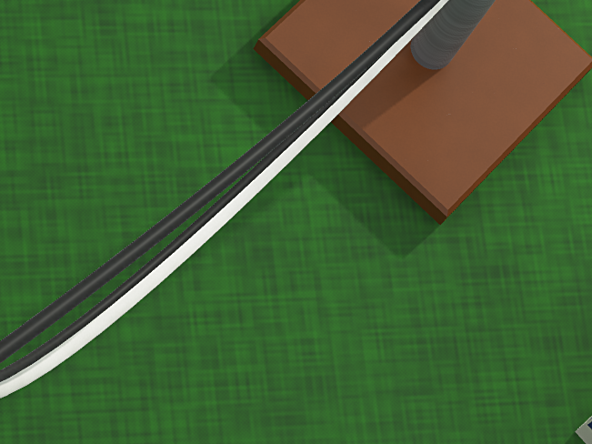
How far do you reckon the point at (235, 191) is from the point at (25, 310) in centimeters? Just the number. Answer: 18.8
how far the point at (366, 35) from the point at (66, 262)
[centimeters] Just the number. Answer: 18.2
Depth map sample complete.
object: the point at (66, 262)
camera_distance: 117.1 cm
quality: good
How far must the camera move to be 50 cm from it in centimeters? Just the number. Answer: 67.1
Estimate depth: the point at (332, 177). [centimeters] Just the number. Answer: 121.9
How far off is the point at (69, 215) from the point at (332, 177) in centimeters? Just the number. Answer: 13.2
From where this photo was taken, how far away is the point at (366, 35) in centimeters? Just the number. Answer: 123.3
